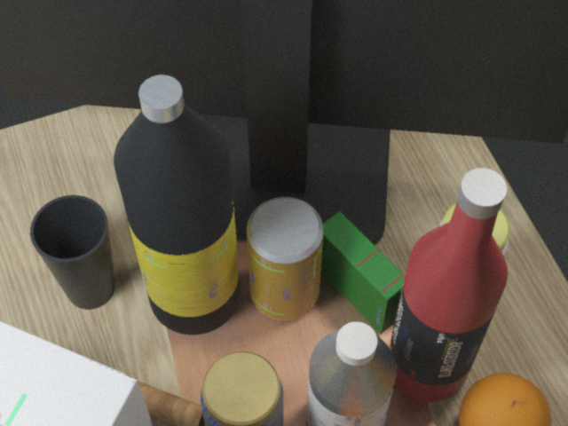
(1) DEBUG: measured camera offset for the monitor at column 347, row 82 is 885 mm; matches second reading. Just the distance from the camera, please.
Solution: 885 mm
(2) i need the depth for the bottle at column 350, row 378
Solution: approximately 754 mm
